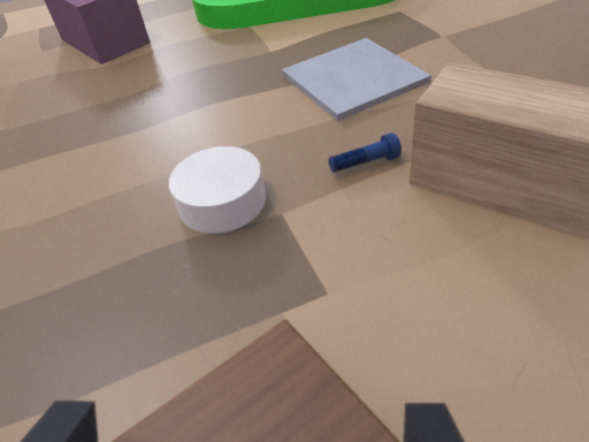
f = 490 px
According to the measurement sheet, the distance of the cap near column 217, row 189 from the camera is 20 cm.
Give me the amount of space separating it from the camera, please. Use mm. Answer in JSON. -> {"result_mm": 200}
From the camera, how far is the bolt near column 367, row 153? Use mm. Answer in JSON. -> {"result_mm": 218}
